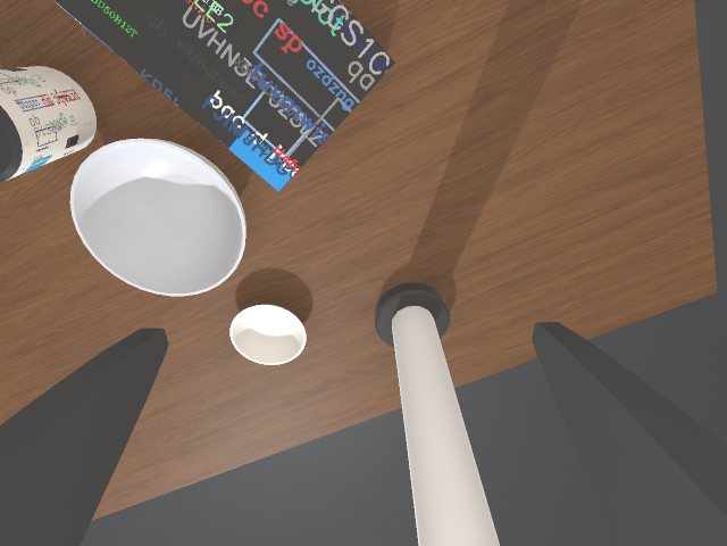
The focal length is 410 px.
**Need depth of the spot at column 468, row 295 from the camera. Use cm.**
About 49.6 cm.

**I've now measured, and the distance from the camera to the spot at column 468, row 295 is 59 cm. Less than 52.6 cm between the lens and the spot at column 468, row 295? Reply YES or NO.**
NO.

